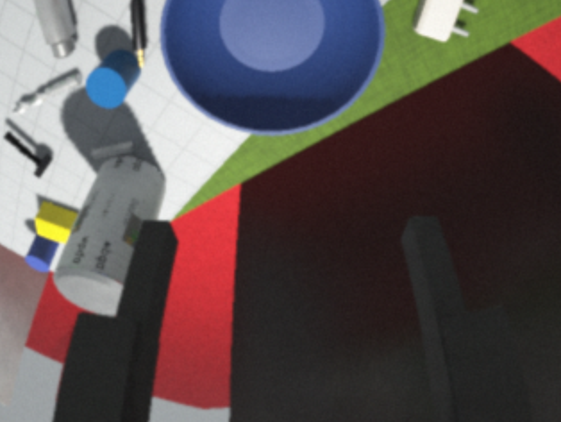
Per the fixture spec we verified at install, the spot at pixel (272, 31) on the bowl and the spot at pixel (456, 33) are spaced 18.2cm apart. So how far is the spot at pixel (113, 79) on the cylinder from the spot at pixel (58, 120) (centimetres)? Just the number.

13.6

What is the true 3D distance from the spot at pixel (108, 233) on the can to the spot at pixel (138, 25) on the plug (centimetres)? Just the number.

19.1

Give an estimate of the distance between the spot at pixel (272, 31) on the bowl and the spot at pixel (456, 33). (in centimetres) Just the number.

18.2

